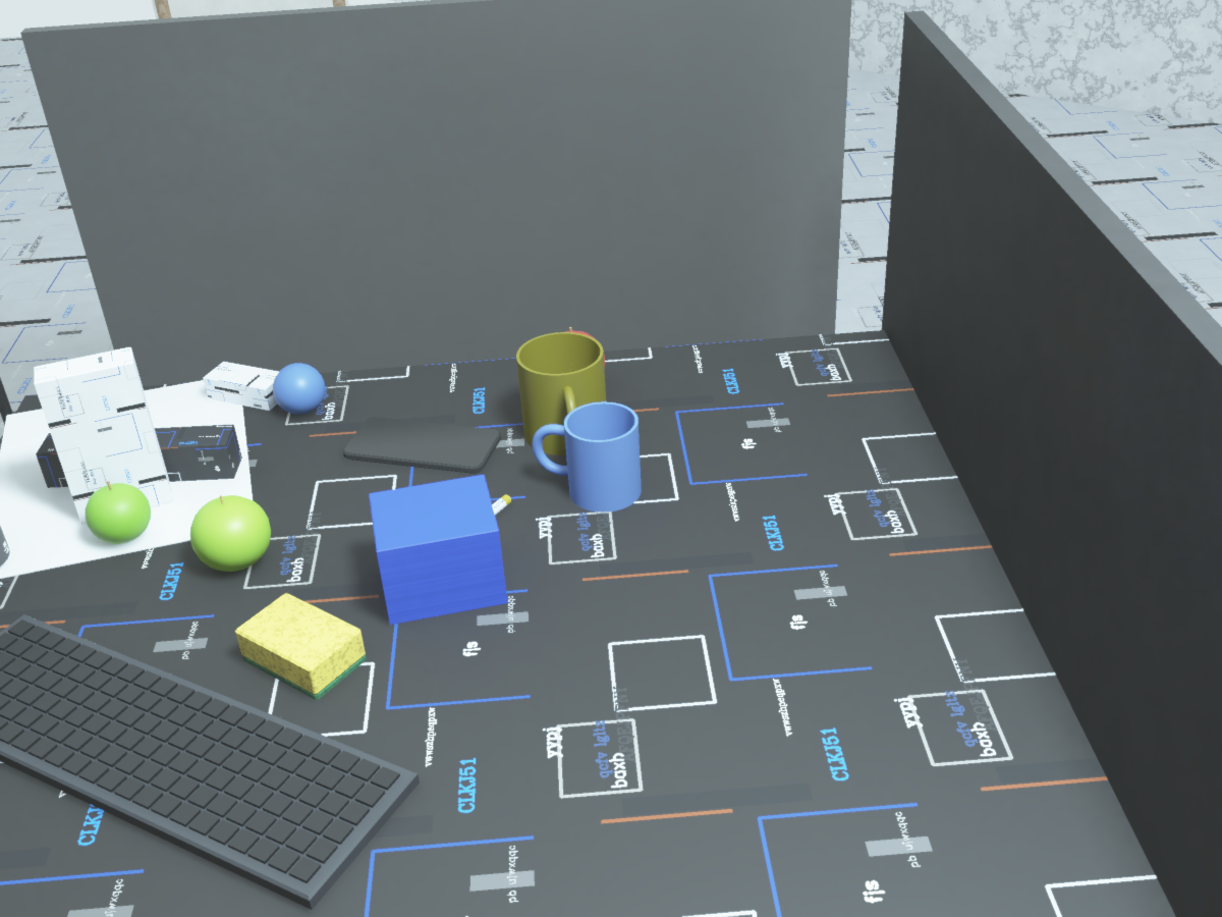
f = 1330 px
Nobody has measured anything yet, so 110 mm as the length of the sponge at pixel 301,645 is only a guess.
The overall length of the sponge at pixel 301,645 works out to 100 mm.
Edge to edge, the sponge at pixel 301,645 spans 68 mm.
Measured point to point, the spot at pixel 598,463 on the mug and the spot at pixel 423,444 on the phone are 230 mm apart.
